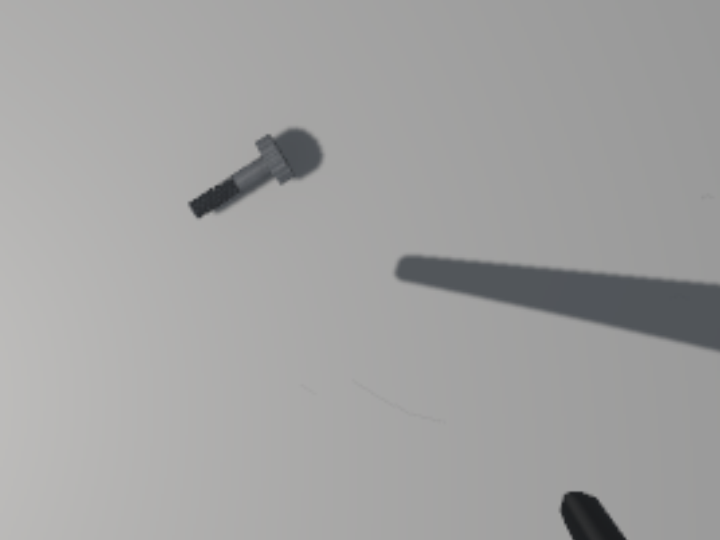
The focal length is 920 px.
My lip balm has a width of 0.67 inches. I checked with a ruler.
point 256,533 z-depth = 9 inches
